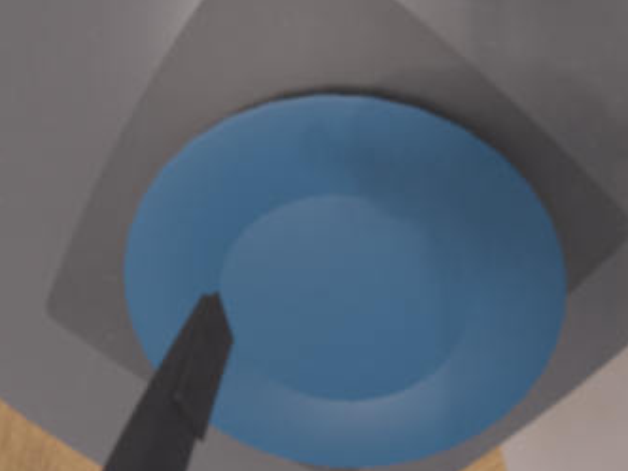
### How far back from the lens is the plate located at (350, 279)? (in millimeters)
248 mm

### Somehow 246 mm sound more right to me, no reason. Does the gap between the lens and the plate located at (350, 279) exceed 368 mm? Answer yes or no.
no

